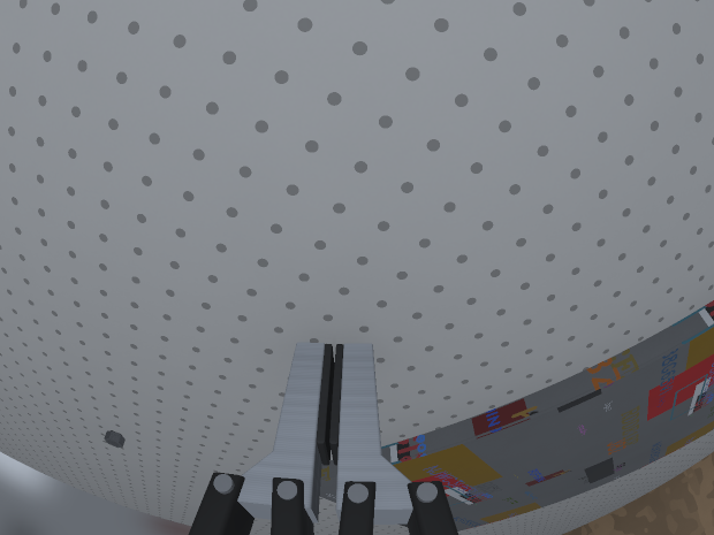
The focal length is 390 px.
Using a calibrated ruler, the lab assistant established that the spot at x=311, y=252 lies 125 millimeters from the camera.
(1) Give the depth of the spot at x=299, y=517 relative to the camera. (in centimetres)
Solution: 9.4 centimetres
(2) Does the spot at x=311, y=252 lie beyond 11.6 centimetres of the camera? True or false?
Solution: true
